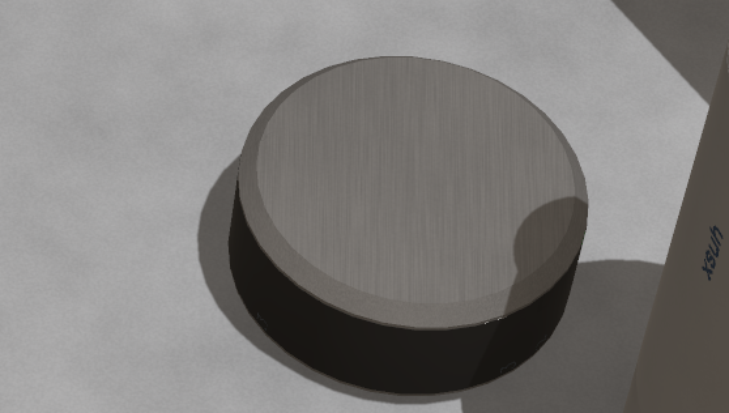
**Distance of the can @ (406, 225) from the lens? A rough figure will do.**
about 0.9 m

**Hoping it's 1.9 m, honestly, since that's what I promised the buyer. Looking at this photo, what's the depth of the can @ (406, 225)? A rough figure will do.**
about 0.9 m

